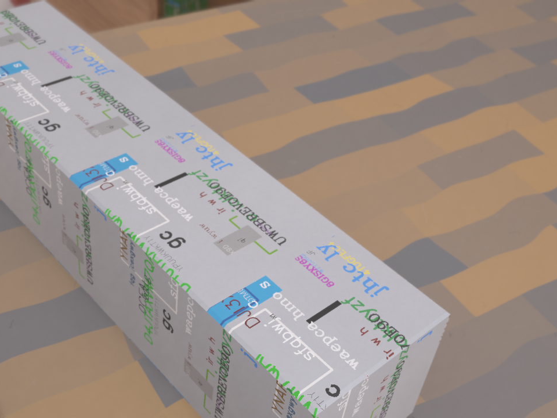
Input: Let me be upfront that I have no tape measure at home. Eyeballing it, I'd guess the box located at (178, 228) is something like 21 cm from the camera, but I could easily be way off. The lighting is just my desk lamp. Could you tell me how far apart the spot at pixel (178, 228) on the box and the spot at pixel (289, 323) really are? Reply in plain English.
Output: A straight line from the spot at pixel (178, 228) on the box to the spot at pixel (289, 323) would be 3.9 cm long.
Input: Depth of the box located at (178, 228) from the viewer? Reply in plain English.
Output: The range from the camera to the box located at (178, 228) is 18.9 cm.
